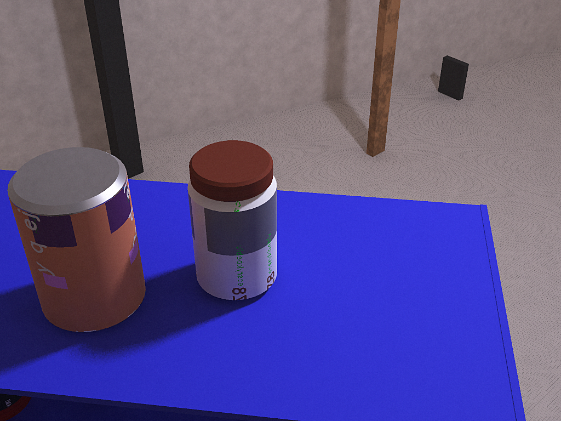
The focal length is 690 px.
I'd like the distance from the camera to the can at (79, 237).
16.7 inches or so.
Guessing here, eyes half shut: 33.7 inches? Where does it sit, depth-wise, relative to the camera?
Around 16.7 inches.
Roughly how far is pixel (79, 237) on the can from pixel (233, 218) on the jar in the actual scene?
3.8 inches
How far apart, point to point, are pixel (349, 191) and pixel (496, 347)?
About 101.1 inches apart.
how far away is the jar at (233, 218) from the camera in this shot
I'd say 17.8 inches.
